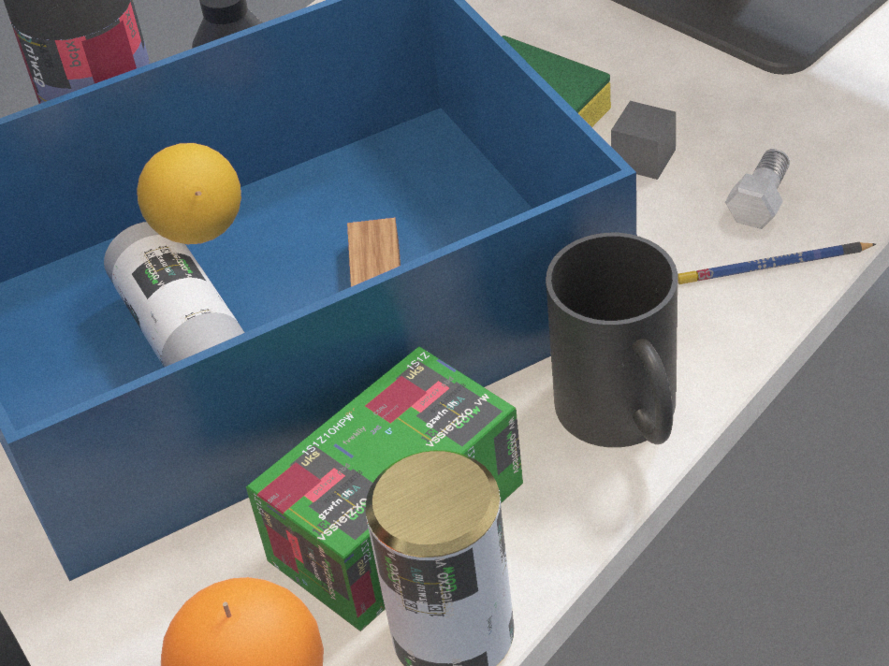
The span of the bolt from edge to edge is 1.2 inches.
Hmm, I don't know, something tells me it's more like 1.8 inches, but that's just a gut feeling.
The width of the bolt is 1.2 inches.
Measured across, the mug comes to 2.8 inches.
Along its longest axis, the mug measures 5 inches.
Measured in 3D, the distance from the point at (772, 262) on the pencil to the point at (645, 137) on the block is 5 inches.
